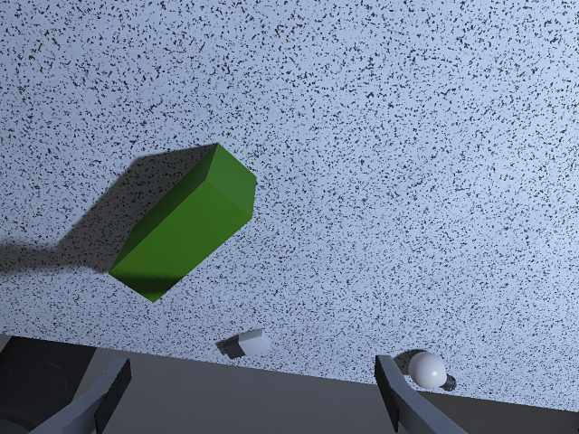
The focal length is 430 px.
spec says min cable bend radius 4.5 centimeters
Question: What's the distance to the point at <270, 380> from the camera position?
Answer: 172 centimeters

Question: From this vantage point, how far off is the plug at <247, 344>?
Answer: 36 centimeters

